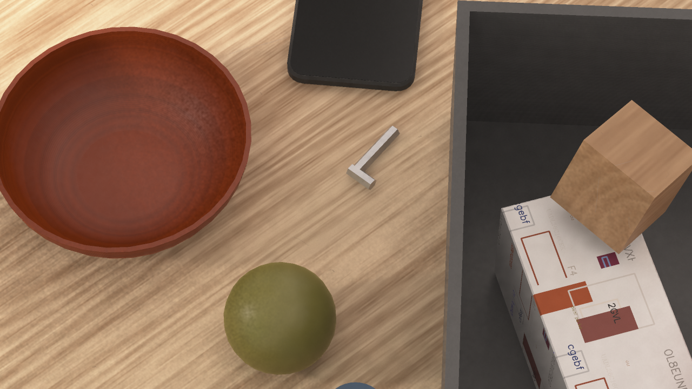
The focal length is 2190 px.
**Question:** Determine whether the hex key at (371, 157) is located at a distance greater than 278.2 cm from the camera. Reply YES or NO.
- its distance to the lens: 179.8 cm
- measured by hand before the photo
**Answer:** NO

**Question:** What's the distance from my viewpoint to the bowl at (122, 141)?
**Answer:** about 181.2 cm

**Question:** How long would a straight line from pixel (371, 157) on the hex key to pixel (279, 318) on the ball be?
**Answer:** about 20.9 cm

